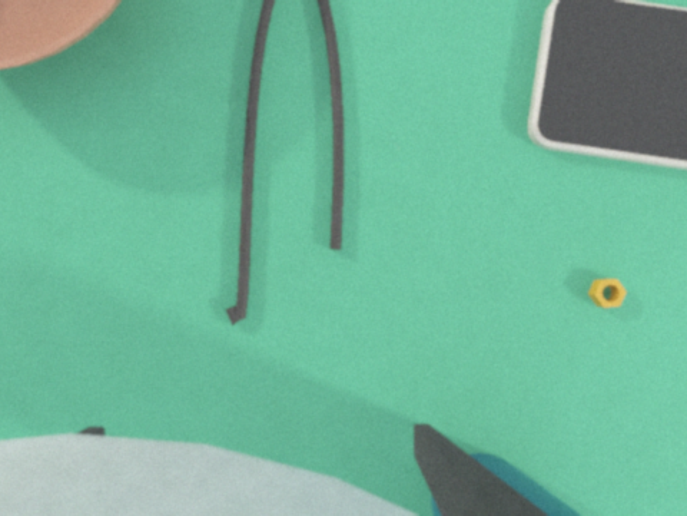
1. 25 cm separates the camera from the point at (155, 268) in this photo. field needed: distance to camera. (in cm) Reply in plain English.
Along the camera's viewing axis, the point at (155, 268) is 25 cm out.
